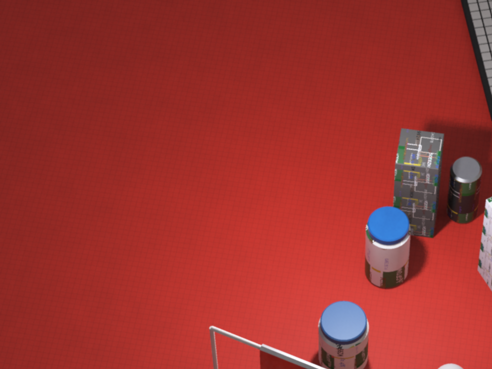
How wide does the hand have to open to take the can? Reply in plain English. Probably around 0.05 m.
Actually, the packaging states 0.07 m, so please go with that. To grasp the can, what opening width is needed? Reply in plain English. It's 0.07 m, as stated.
